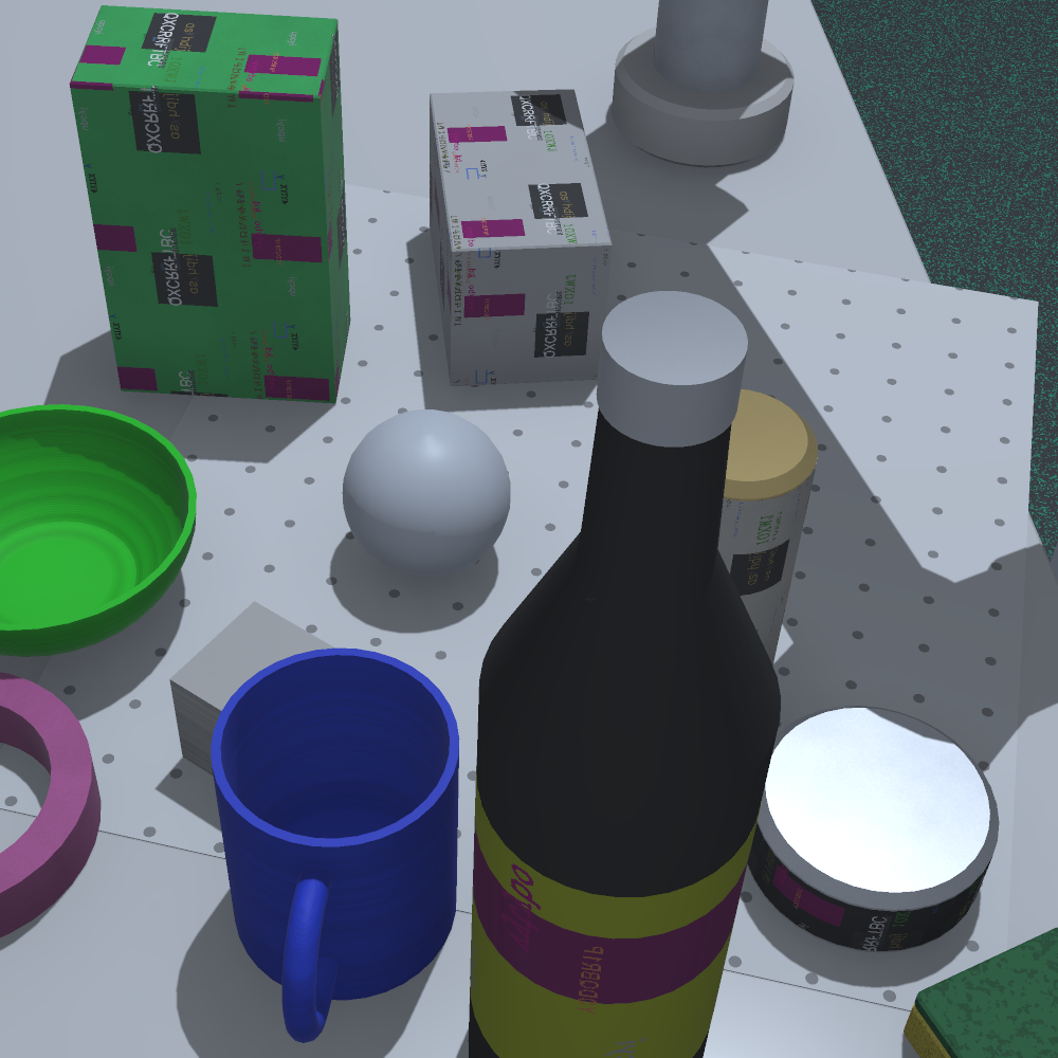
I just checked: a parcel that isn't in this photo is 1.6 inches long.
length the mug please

roughly 4.6 inches

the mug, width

roughly 2.9 inches

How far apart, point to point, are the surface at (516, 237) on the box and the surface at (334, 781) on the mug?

roughly 10.1 inches

